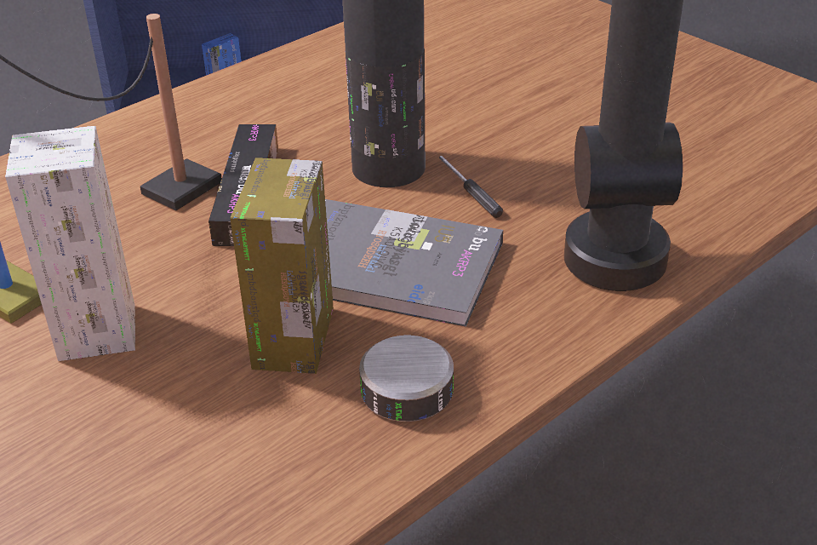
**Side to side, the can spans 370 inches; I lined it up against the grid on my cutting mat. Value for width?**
370 inches can't be right. It looks like about 3 inches.

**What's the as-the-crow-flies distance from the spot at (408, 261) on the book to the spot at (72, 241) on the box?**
13 inches

